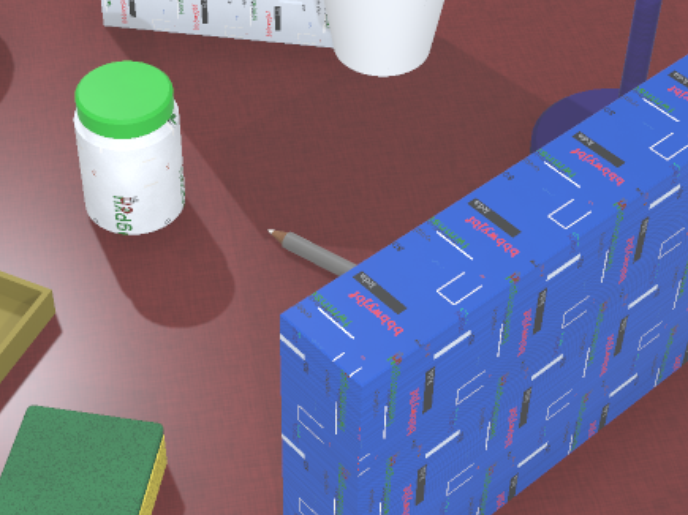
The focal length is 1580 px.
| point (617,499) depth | 33.2in |
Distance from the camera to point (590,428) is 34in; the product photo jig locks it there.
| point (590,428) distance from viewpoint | 34in |
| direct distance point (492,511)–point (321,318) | 8.1in |
